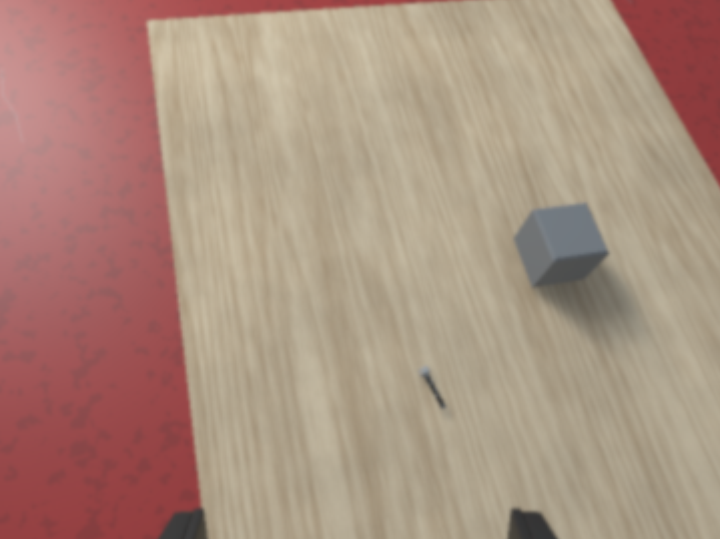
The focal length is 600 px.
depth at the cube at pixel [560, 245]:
26.5 cm
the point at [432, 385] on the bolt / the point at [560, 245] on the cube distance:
8.4 cm
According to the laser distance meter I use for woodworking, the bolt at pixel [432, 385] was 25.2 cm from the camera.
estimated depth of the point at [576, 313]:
28.1 cm
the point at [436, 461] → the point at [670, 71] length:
28.2 cm
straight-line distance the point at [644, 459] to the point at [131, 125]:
28.4 cm
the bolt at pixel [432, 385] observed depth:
25.2 cm
